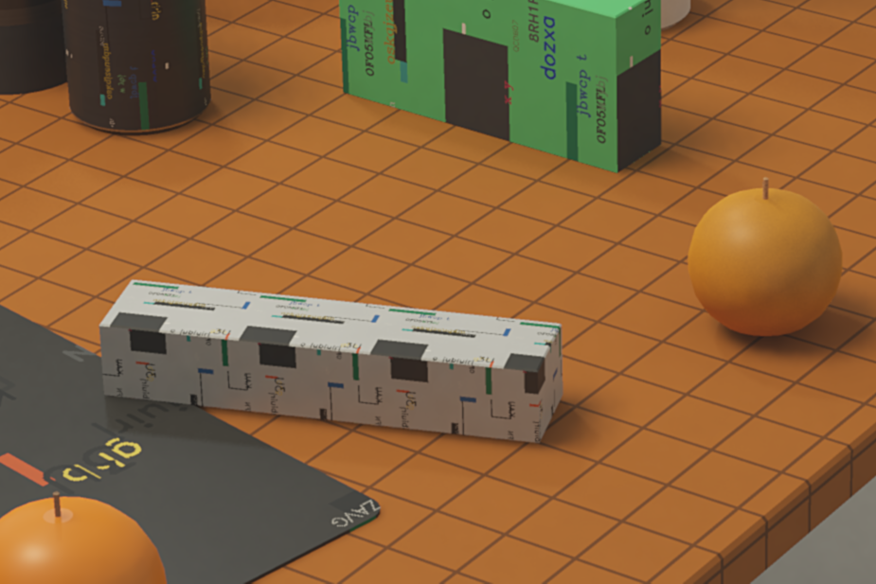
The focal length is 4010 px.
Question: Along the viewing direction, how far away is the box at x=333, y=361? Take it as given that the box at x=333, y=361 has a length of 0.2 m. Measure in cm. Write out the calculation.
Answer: Real size = 20.0 cm (from the question)
Edge pixels: (99, 337), (562, 384)
Size in pixels = √((562 - 99)² + (384 - 337)²) = 465 px
Distance from the camera = focal length × real size / size in pixels = 4010 × 20.0 / 465 = 172.5 cm
